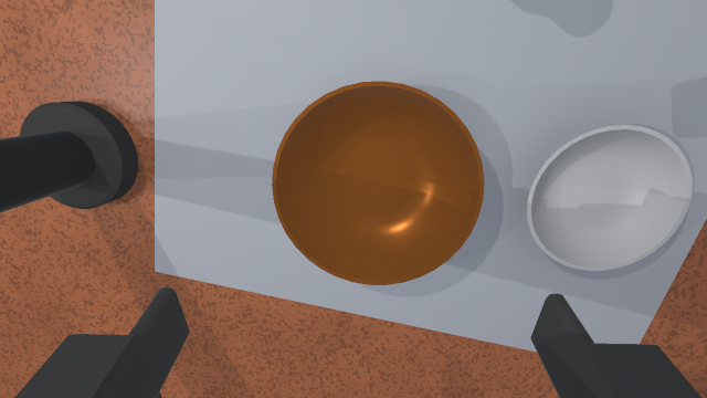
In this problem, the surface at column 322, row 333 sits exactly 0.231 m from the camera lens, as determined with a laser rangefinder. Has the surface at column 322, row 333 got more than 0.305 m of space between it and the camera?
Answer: No
